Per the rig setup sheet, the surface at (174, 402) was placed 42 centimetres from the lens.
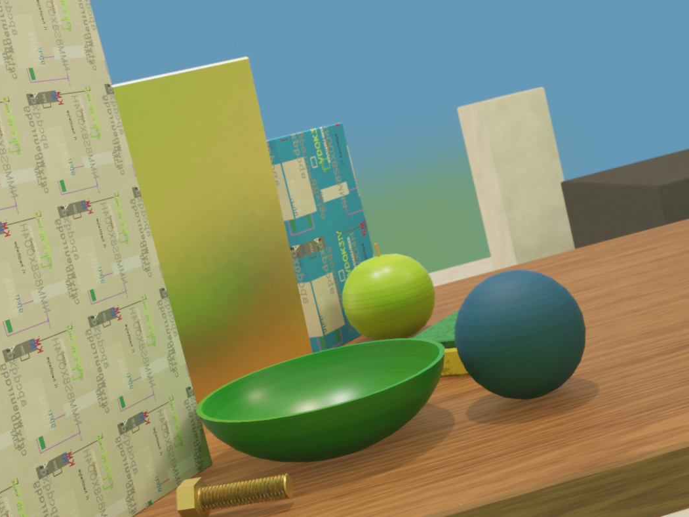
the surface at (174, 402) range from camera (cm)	42
